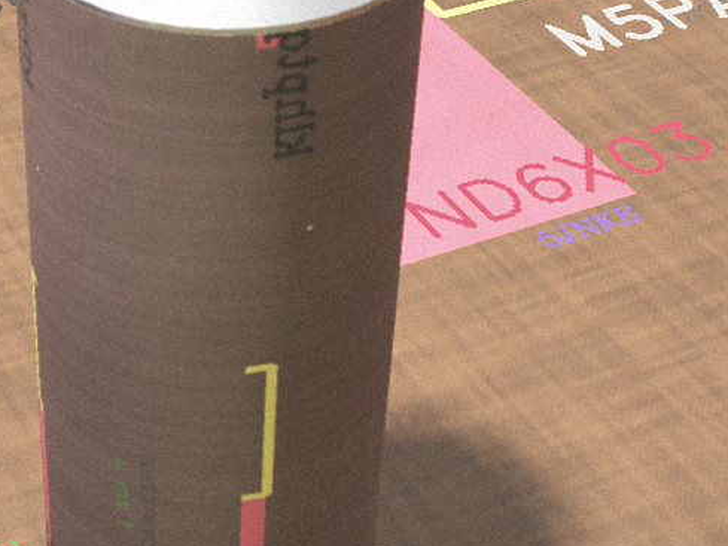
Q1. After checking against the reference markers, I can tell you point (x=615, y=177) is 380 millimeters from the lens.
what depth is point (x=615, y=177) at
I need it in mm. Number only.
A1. 380

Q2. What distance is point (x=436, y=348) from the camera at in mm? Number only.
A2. 336

